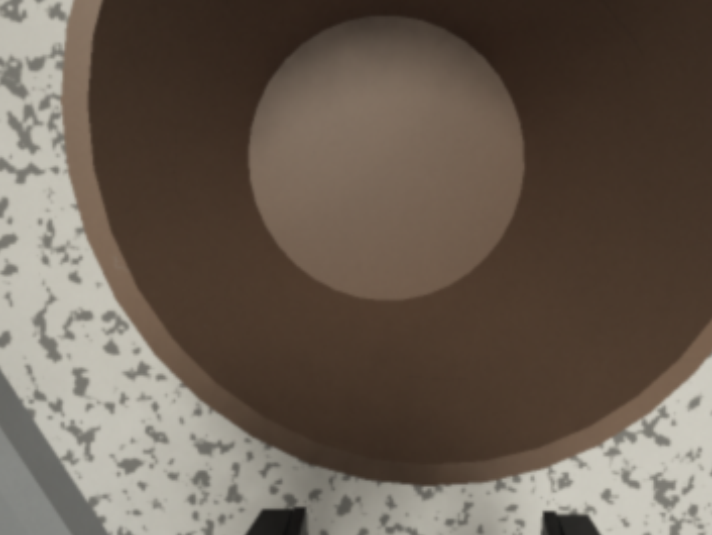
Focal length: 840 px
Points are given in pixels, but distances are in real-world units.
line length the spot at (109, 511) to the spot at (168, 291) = 94 mm
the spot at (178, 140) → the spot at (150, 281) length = 33 mm
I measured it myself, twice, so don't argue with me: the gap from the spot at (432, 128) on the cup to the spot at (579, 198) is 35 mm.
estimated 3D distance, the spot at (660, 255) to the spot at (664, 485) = 82 mm
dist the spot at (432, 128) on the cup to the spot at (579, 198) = 35 mm
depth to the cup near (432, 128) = 164 mm
